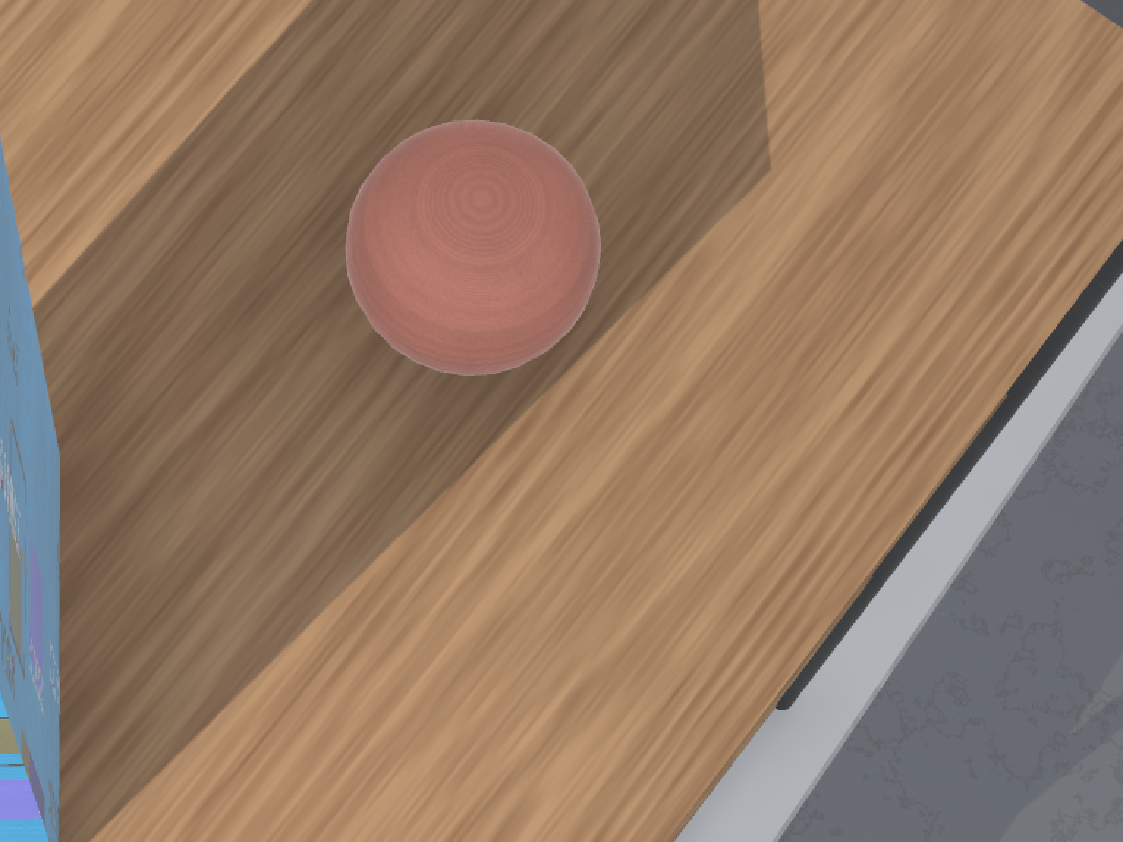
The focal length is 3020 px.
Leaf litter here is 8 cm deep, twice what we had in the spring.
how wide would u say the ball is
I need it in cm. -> 5.5 cm.
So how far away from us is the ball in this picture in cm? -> 64.5 cm.
